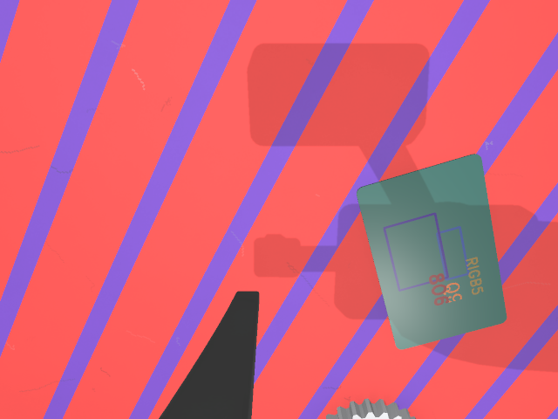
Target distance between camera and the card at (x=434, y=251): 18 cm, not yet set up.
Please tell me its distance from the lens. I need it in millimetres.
That's 203 mm.

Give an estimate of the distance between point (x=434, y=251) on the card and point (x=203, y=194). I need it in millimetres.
roughly 106 mm

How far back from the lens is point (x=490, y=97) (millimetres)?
It's roughly 181 mm from the lens.

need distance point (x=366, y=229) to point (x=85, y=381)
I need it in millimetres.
Approximately 156 mm.

